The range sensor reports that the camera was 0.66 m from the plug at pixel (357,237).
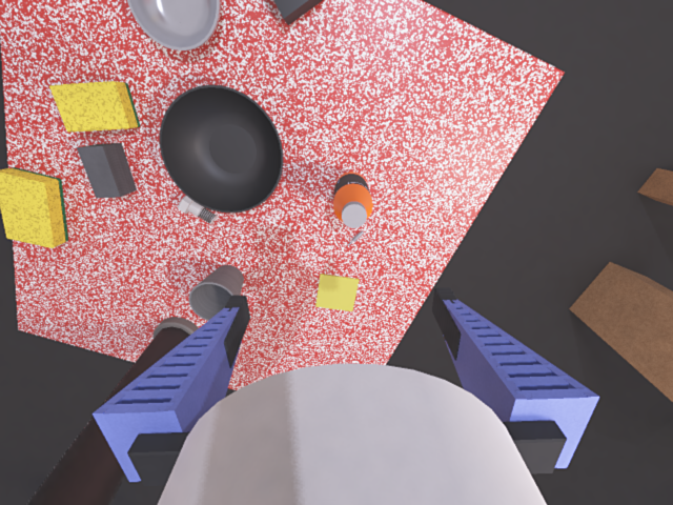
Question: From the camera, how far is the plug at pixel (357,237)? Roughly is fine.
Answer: 0.66 m

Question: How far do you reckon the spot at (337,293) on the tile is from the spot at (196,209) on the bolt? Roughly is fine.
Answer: Roughly 0.35 m

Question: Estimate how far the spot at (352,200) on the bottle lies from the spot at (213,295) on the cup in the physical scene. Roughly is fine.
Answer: Roughly 0.4 m

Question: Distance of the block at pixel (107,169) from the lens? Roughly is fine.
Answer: Roughly 0.56 m

